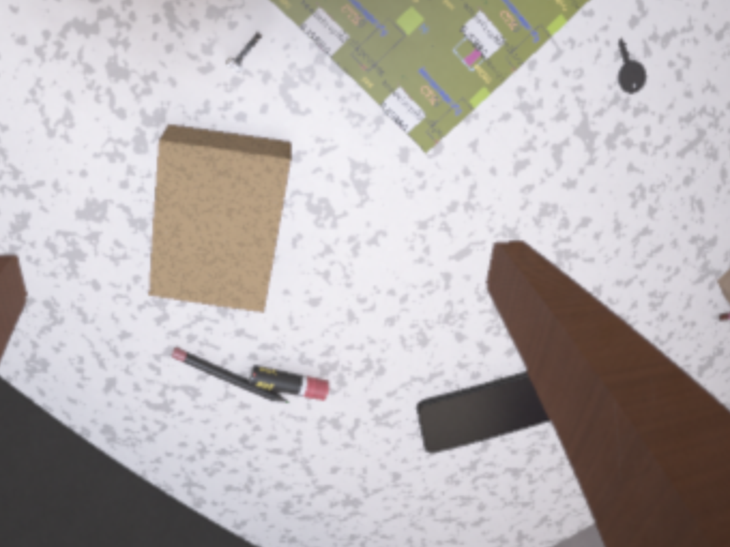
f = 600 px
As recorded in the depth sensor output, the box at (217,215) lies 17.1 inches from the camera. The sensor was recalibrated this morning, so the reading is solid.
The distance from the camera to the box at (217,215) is 17.1 inches.
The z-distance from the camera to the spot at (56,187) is 17.6 inches.
